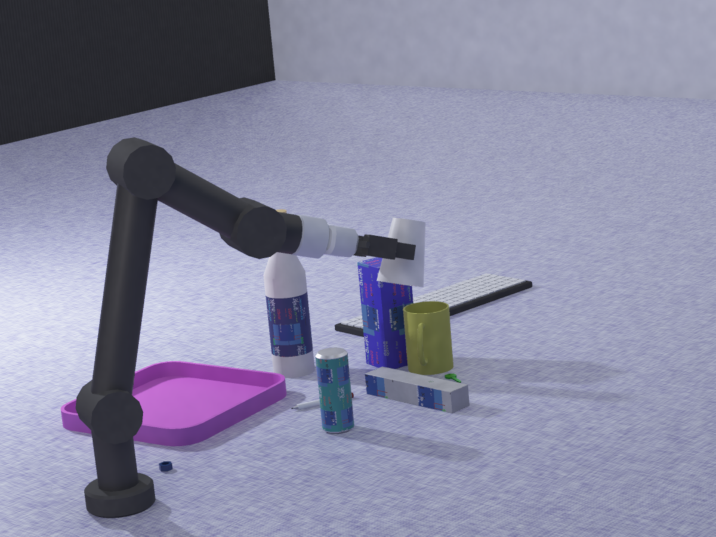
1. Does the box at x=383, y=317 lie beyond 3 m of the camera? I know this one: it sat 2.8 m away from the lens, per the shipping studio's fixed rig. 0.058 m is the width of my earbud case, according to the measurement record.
no
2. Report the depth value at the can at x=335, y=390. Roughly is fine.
2.5 m
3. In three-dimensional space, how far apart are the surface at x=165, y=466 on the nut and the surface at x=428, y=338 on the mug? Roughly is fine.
0.5 m
